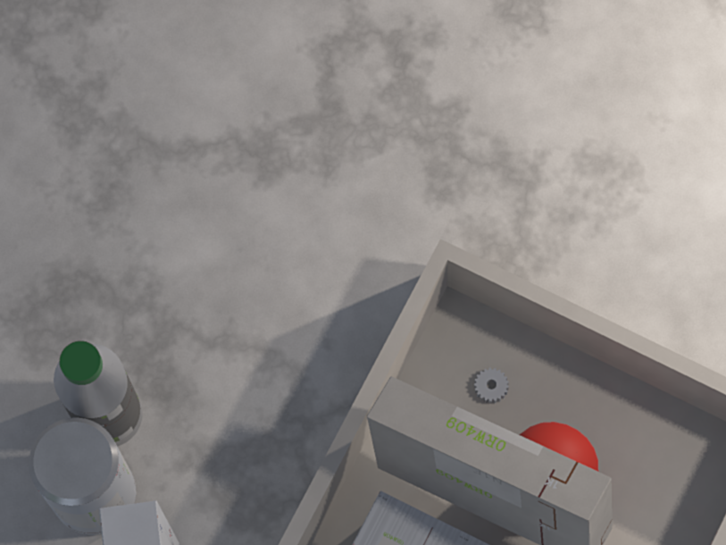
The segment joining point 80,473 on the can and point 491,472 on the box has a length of 0.3 metres.
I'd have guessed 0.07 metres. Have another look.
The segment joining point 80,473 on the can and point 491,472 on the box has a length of 0.3 metres.
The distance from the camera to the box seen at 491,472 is 1.84 metres.
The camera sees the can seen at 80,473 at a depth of 1.89 metres.
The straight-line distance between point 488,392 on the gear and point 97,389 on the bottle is 0.32 metres.
